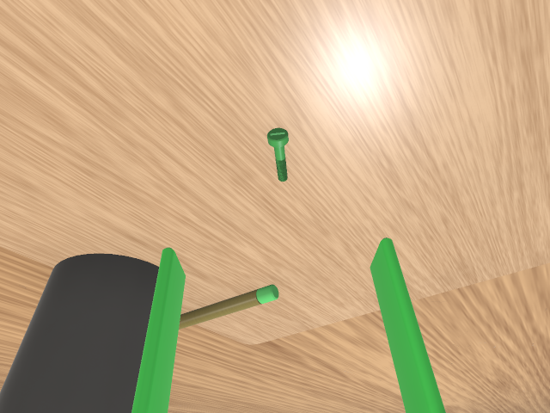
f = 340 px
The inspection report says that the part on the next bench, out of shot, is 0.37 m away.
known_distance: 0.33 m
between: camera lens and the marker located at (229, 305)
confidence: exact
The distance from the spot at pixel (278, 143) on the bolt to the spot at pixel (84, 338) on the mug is 0.19 m.
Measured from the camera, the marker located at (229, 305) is 0.33 m away.
